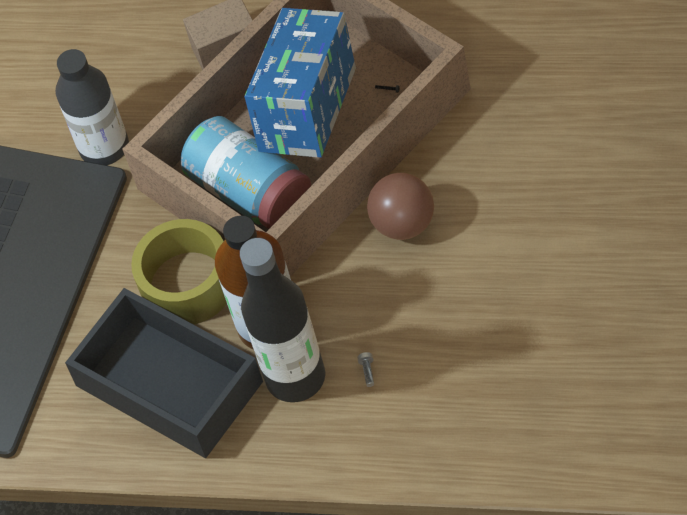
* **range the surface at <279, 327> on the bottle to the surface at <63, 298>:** 1ft
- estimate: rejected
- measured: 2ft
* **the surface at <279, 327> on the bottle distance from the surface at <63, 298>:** 2ft
